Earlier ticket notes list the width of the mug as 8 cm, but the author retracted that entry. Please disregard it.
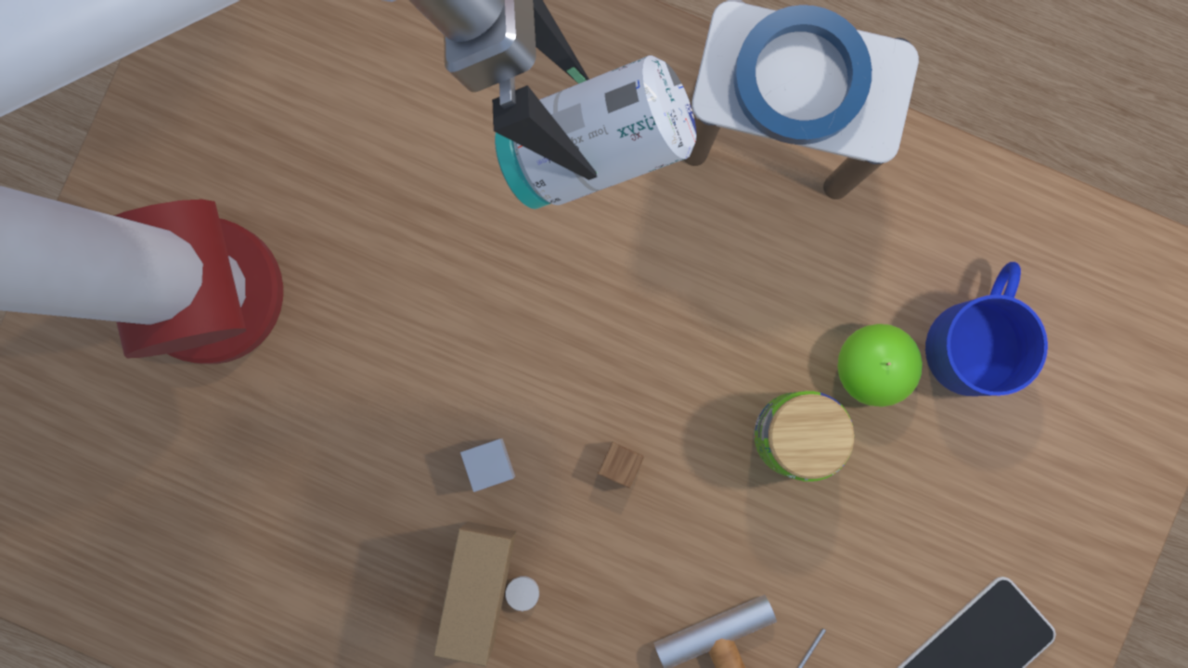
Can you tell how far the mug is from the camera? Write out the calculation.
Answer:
Actual size ≈ 10.3 cm
Edge pixels: (940, 382), (1034, 311)
Size in the image = √((1034 − 940)² + (382 − 311)²) = 118 px
Focal length ≈ 1510 px
Distance = focal length × actual size ÷ size in the image = 1510 × 10.3 ÷ 118 = 131.8 cm
